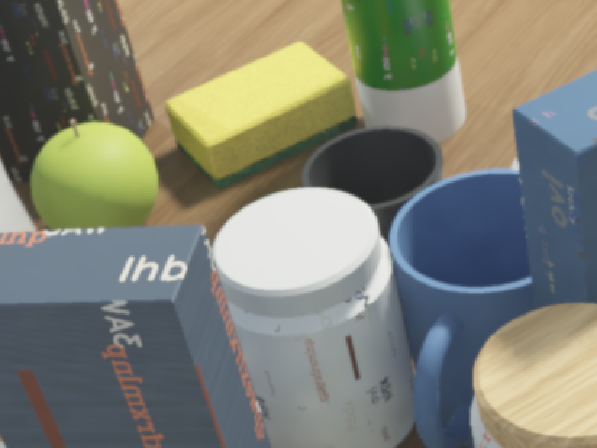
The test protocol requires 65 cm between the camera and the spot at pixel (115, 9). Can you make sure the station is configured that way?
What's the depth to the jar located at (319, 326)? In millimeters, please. Depth: 525mm.
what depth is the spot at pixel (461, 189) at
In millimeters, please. Roughly 581mm.
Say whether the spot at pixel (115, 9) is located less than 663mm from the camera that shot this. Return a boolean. false
